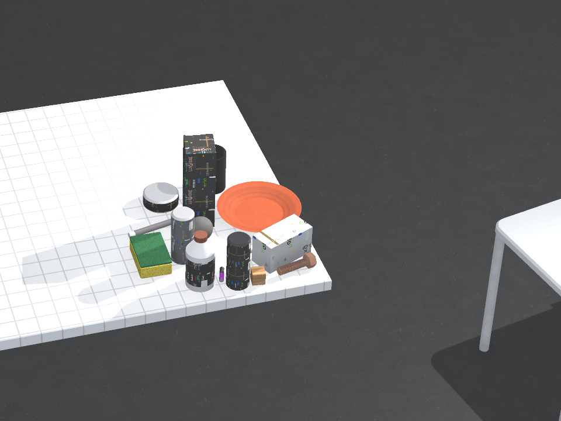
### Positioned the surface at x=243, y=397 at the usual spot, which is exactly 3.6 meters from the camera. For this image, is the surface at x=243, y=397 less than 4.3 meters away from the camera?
yes

